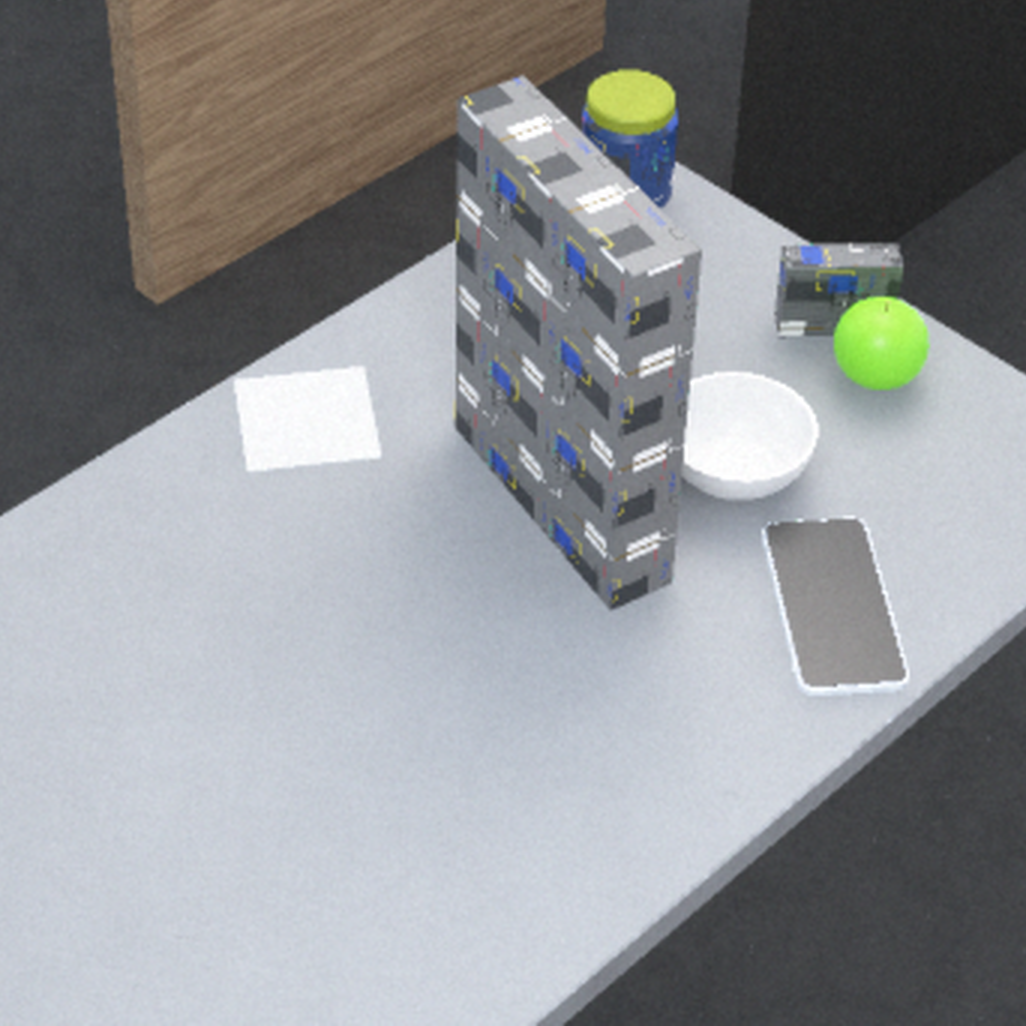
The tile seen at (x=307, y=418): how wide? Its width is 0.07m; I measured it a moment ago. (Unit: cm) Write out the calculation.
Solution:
Real span = 7.0 cm (as stated)
Answer: 7.0 cm
